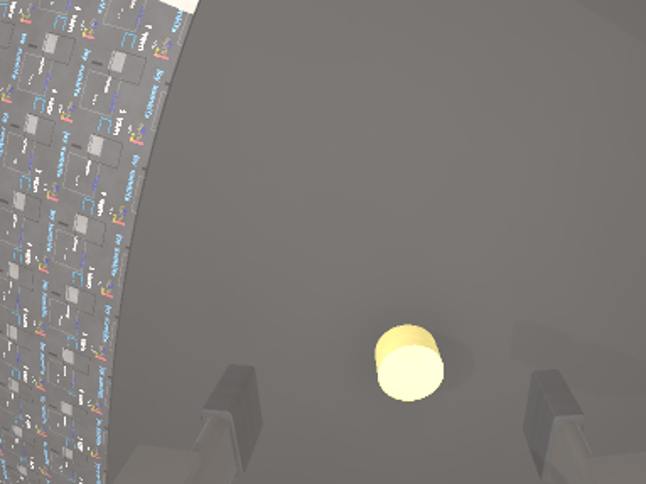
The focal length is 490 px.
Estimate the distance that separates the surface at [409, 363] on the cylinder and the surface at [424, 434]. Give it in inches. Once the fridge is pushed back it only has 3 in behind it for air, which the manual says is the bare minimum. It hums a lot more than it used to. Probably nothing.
3
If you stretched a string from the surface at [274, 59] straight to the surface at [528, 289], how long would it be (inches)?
7.3
